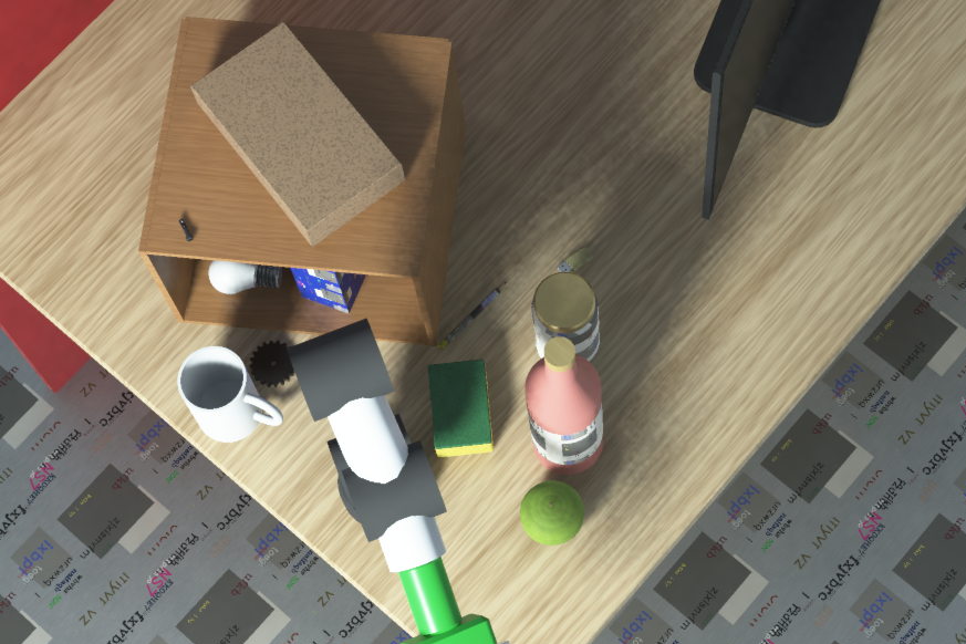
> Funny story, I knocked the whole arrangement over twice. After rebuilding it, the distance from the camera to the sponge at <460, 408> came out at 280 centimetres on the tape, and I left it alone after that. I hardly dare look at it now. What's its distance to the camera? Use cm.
280
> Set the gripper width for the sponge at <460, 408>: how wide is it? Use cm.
7
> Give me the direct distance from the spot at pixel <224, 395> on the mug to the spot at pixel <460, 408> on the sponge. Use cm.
30
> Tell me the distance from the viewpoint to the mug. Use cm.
286
